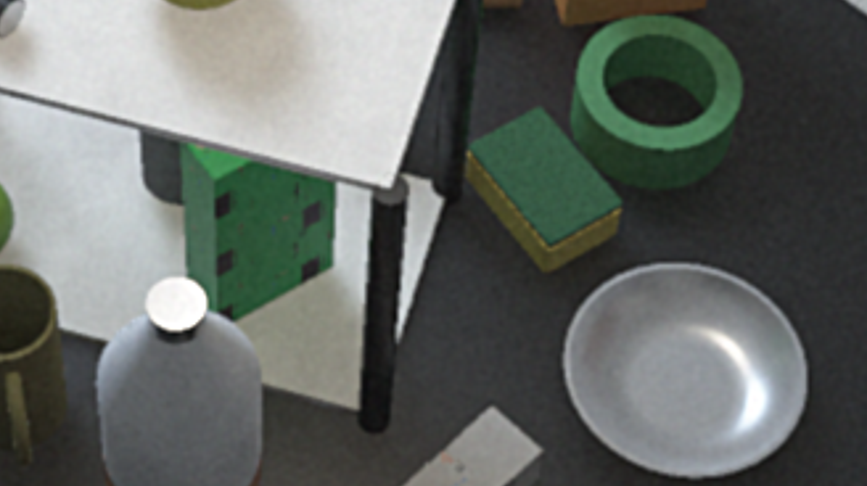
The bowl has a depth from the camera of 1.72 m.
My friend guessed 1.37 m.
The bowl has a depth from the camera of 1.72 m.
